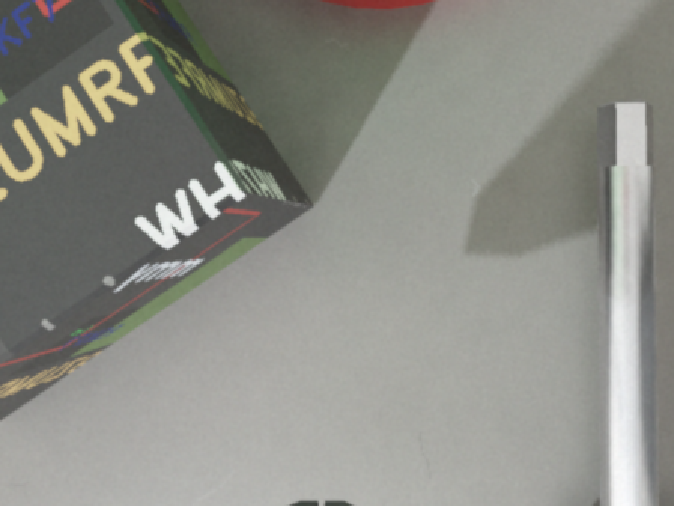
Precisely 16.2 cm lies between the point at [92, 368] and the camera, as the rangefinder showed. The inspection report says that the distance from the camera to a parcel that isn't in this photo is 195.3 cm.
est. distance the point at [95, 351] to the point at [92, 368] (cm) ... 0.9
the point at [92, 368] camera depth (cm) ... 16.2
